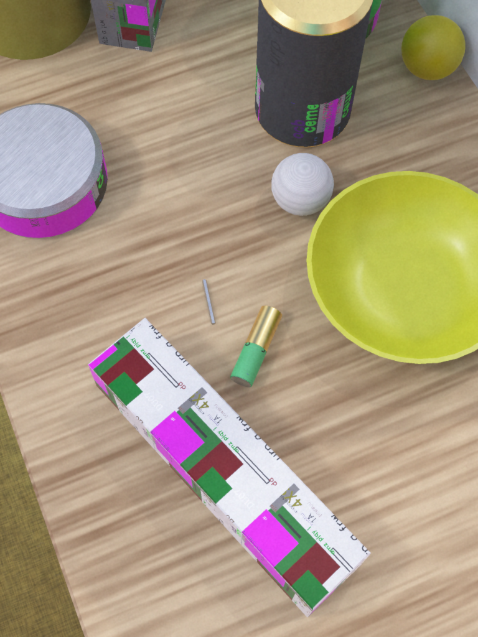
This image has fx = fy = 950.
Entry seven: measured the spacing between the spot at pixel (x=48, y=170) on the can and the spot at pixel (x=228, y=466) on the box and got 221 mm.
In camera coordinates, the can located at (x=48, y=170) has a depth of 595 mm.
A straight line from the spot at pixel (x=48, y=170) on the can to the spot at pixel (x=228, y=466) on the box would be 221 mm long.
